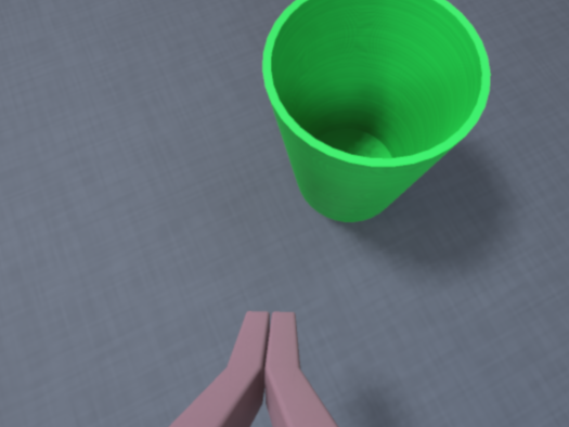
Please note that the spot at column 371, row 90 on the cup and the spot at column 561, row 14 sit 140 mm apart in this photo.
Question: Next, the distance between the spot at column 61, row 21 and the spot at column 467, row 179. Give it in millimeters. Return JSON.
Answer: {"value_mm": 229}

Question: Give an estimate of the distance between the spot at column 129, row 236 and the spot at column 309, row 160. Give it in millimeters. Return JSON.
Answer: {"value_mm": 105}

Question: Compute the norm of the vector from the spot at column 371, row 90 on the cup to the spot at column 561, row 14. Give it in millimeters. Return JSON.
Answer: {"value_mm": 140}

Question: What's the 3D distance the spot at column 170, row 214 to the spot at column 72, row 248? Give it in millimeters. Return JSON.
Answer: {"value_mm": 45}

